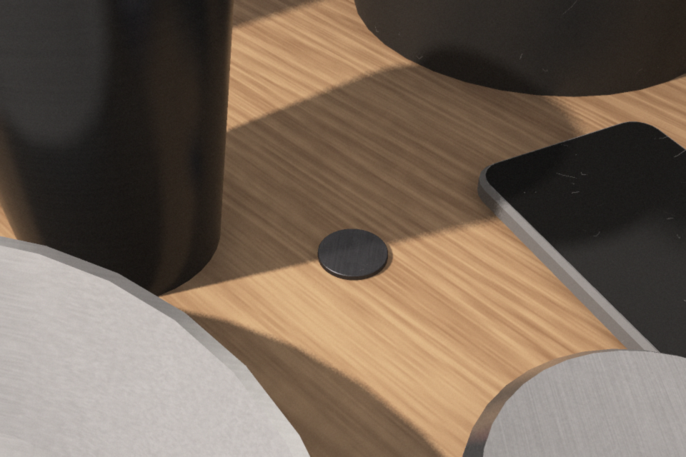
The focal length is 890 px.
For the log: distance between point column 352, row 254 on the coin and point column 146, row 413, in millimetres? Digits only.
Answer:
94
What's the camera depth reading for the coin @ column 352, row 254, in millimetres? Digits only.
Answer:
276
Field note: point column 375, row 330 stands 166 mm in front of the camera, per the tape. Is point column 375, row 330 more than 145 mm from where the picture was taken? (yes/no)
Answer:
Yes.
